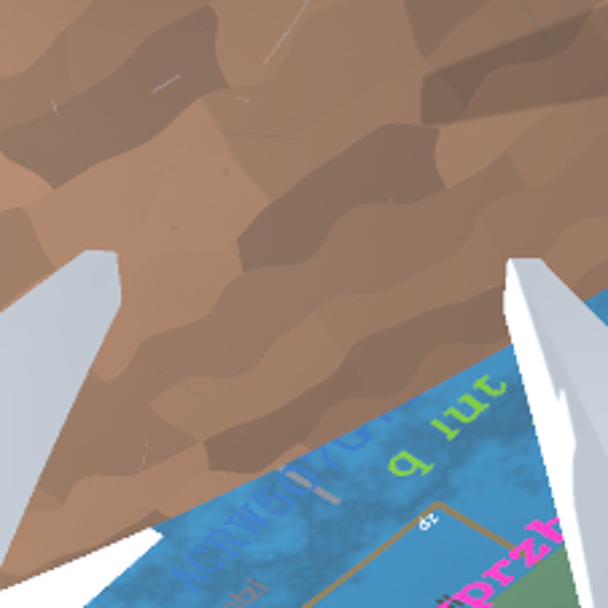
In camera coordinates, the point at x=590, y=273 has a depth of 232 mm.
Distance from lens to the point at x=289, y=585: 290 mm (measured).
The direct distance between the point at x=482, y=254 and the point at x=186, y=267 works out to 87 mm.
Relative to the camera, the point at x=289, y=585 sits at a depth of 290 mm.
